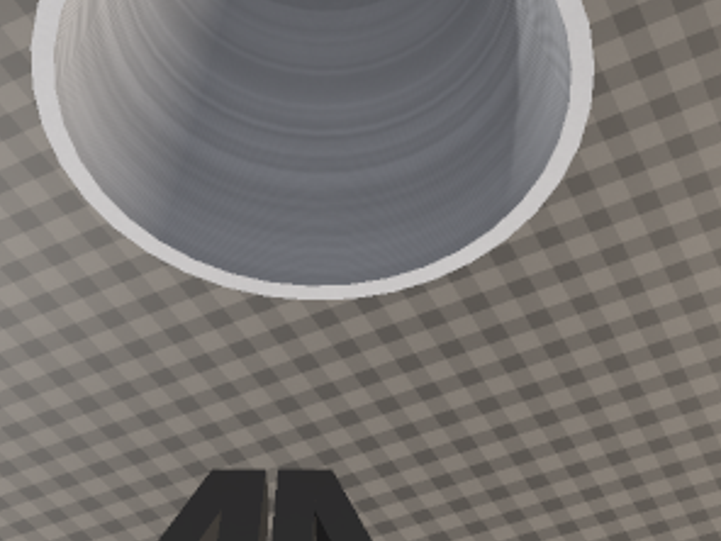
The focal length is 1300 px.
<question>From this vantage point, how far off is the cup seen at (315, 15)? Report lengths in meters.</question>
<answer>0.241 m</answer>
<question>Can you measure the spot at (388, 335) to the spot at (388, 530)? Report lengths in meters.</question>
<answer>0.081 m</answer>
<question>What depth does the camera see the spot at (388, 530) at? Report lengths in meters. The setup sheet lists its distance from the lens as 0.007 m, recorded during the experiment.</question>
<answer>About 0.381 m, going by the photo. Is 0.007 m a typo?</answer>
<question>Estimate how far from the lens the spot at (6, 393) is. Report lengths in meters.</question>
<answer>0.342 m</answer>
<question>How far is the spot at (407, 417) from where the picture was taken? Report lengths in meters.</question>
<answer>0.348 m</answer>
